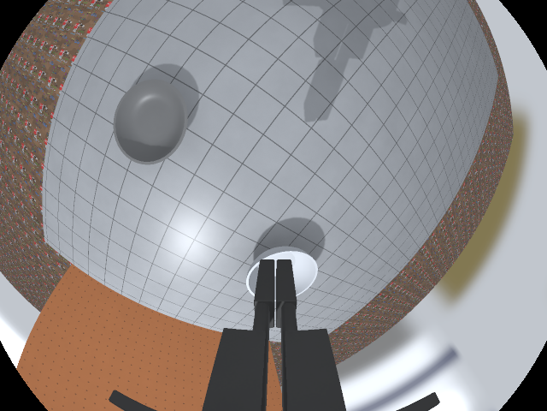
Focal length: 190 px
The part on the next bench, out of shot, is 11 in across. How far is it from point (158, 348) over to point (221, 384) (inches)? Approximately 20.7 in.
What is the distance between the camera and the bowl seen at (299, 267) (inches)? I'd estimate 10.5 in.
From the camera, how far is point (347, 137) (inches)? Roughly 8.1 in.
